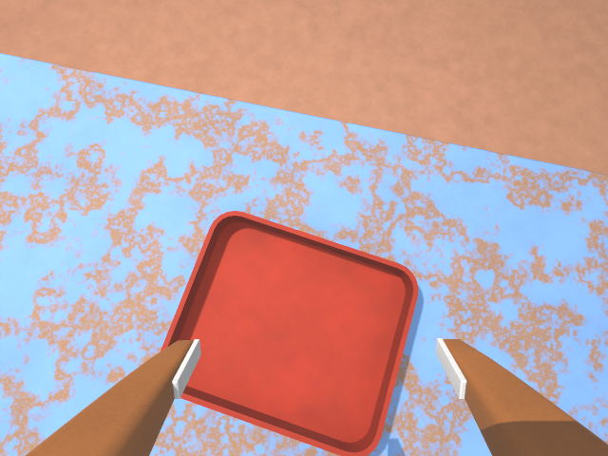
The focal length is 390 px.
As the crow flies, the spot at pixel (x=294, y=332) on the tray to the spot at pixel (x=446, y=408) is 17.5 cm.
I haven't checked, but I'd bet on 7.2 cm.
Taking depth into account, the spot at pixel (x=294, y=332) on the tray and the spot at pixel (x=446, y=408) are 17.5 cm apart.
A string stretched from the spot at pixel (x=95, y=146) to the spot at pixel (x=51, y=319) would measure 20 cm.
